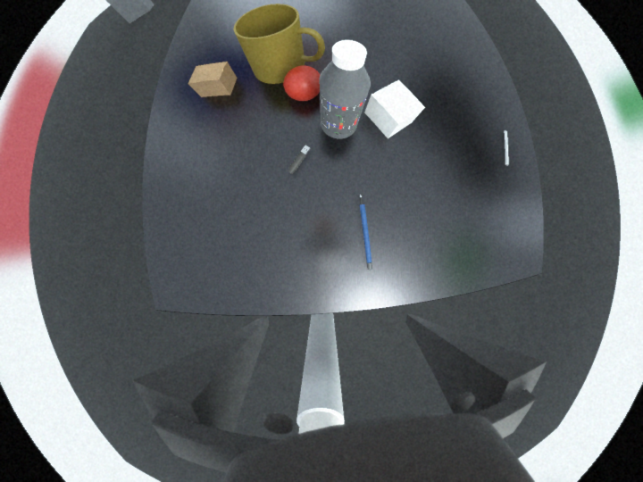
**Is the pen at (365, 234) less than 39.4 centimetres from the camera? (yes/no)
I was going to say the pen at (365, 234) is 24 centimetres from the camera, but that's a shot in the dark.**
Yes

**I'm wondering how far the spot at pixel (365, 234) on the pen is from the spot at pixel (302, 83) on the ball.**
22.9 centimetres

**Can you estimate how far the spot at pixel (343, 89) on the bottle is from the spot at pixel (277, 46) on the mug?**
13.8 centimetres

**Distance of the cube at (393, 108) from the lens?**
23.9 centimetres

